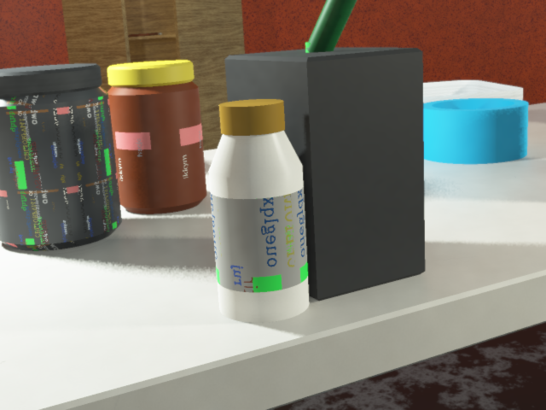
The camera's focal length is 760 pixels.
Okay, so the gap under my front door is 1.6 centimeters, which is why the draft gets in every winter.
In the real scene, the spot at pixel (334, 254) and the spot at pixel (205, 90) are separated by 221 centimeters, point to point.
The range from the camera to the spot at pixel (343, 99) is 36 centimeters.
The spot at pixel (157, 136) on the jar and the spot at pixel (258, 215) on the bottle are 23 centimeters apart.
